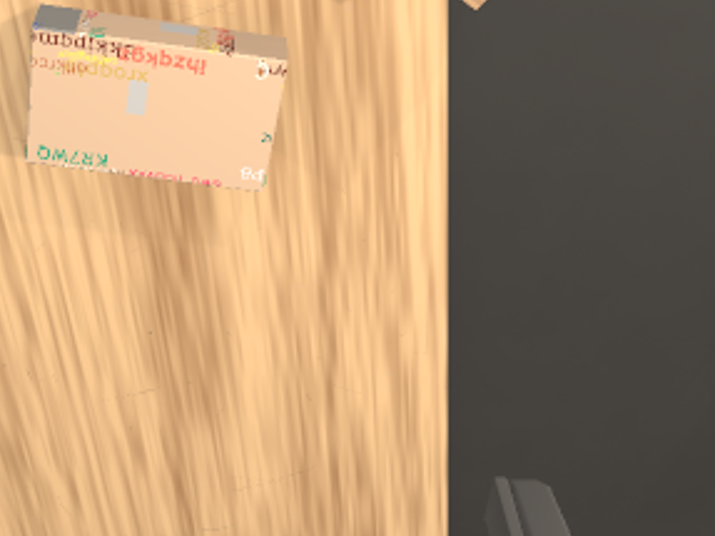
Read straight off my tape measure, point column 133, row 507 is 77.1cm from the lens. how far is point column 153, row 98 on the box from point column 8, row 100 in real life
8.9cm
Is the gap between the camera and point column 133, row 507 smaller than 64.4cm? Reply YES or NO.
NO
